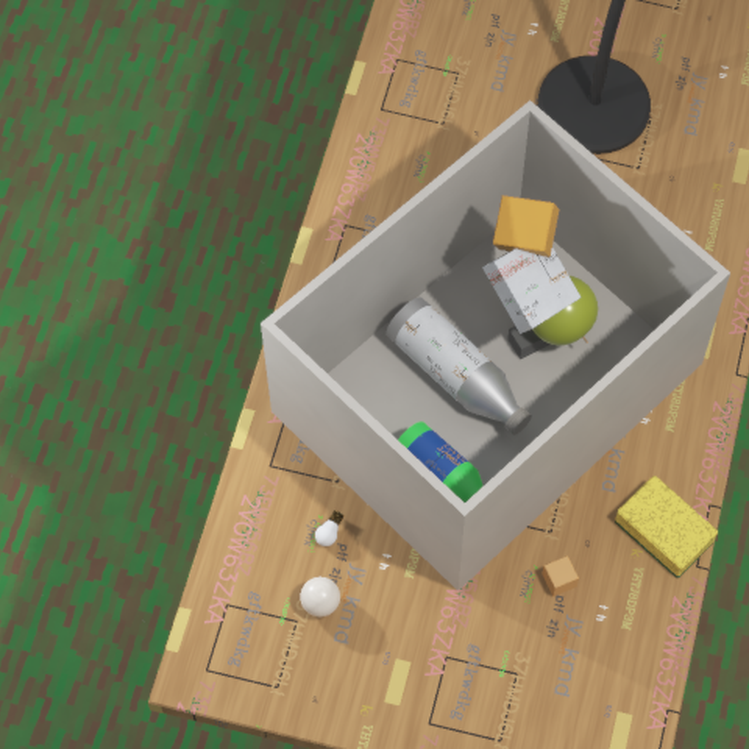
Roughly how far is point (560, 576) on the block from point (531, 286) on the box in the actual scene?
0.32 m

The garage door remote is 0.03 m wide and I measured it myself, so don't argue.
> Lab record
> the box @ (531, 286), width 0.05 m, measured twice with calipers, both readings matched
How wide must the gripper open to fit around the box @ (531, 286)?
0.05 m

